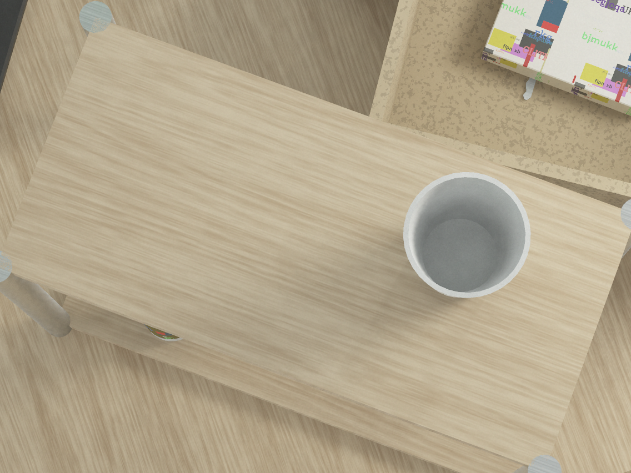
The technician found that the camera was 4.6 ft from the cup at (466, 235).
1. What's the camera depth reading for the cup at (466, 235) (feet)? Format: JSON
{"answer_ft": 4.6}
